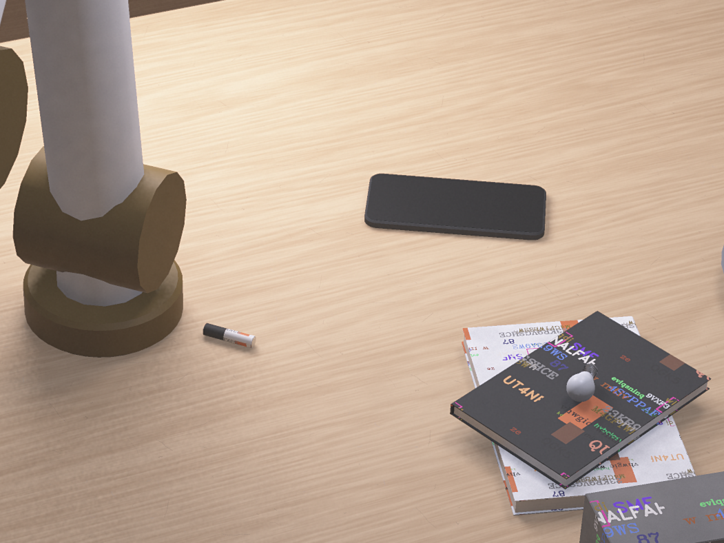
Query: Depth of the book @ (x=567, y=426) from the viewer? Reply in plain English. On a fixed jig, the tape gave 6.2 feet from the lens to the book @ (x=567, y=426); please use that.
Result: 6.2 feet, going by the figure you gave.
